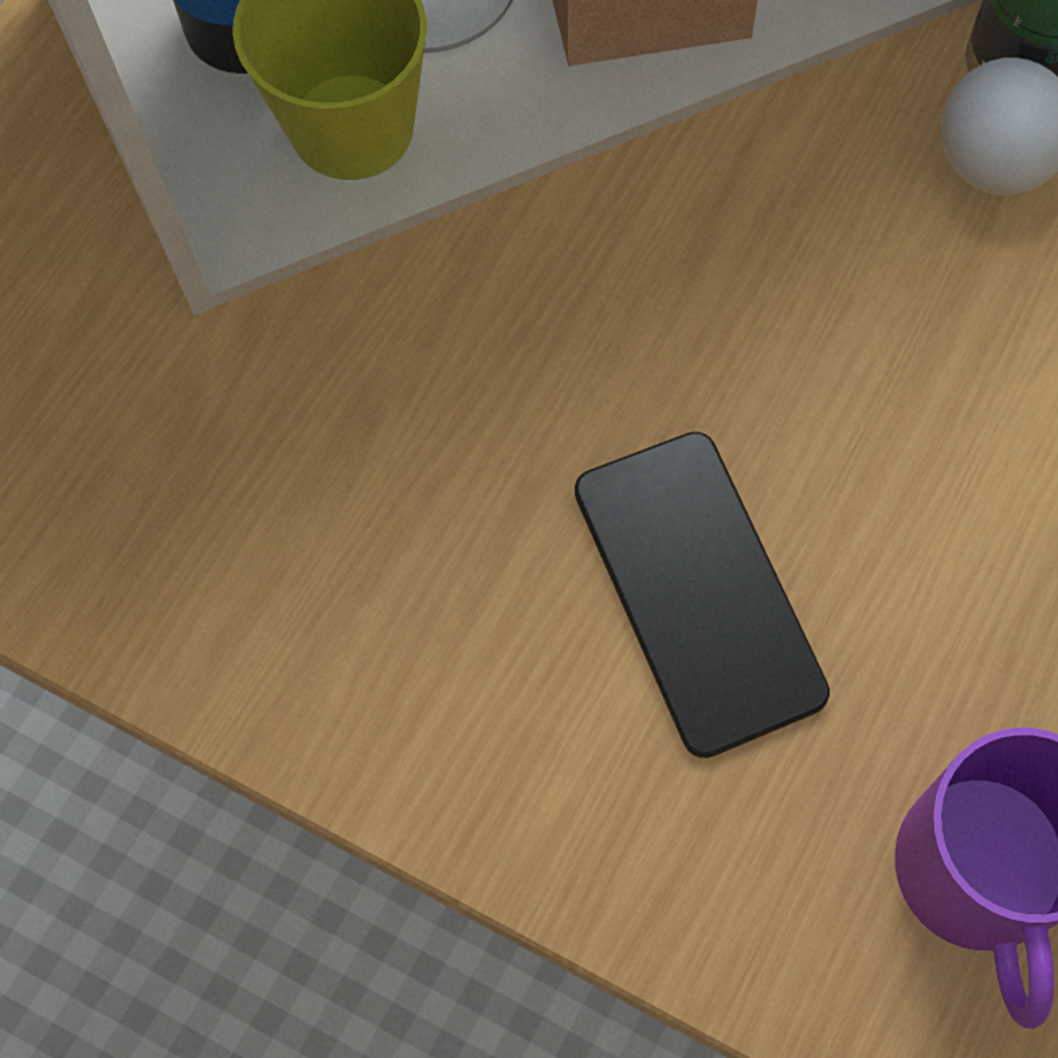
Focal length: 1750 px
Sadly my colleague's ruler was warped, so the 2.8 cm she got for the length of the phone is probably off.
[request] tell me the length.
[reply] 14.6 cm.
